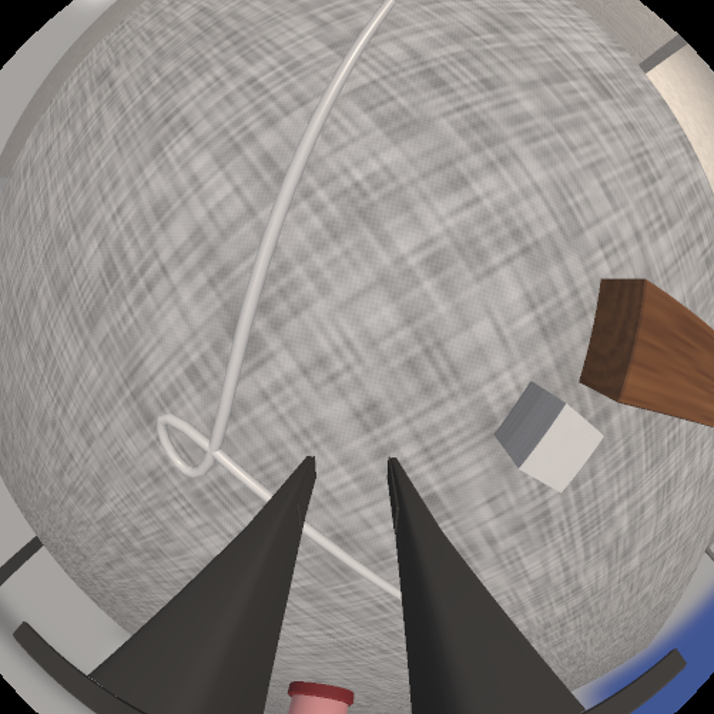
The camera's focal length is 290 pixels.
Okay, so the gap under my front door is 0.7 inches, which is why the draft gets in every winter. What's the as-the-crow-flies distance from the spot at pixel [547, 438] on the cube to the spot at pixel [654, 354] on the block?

2.2 inches.

